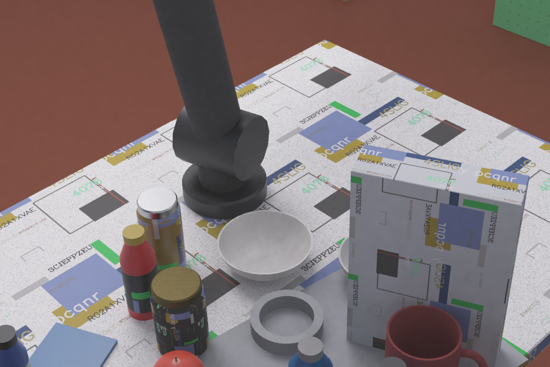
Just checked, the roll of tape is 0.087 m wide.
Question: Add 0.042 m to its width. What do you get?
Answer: 0.129 m

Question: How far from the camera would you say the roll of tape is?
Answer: approximately 1.164 m

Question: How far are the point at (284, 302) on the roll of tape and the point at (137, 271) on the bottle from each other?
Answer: approximately 0.19 m

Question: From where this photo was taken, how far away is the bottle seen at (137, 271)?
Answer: approximately 1.117 m

